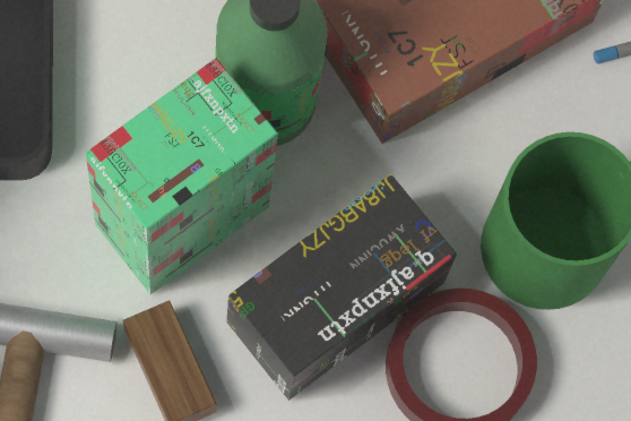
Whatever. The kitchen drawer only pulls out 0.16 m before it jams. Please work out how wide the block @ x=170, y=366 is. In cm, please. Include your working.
Depth ≈ 146.0 cm
Edge pixels: (146, 376), (193, 355)
Span in the image = √((193 - 146)² + (376 - 355)²) = 51 px
Focal length ≈ 2300 px
True span = depth · span in the image / focal length = 146.0 · 51 / 2300 = 3.2 cm
